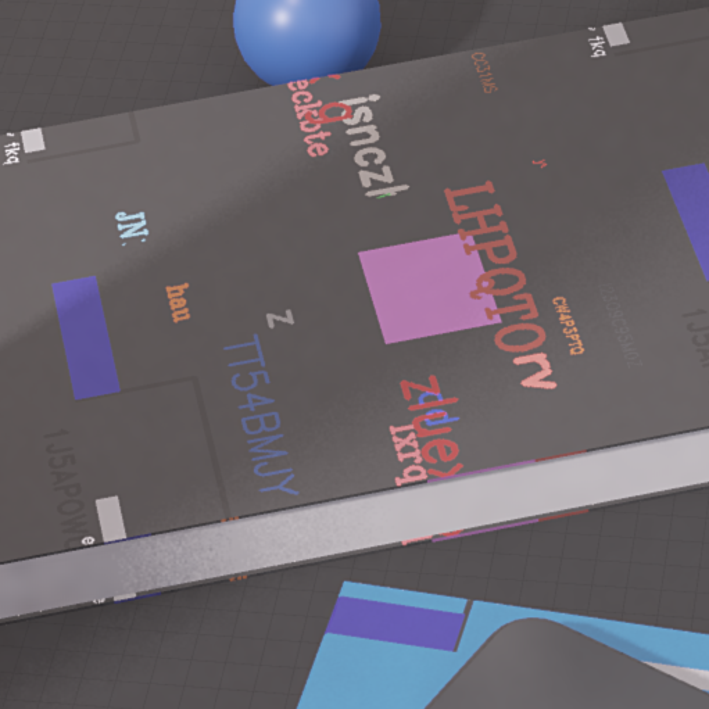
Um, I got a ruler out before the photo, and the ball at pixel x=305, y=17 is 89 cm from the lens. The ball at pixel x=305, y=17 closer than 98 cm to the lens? yes
